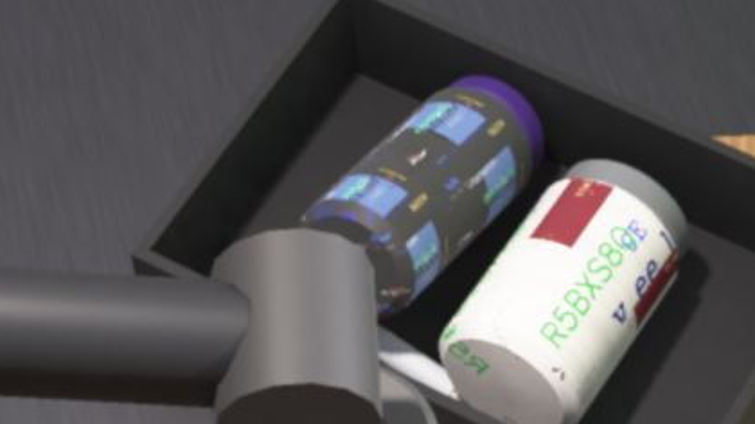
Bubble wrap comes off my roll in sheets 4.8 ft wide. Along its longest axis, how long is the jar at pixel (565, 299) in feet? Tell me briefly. Looks like 0.5 ft.
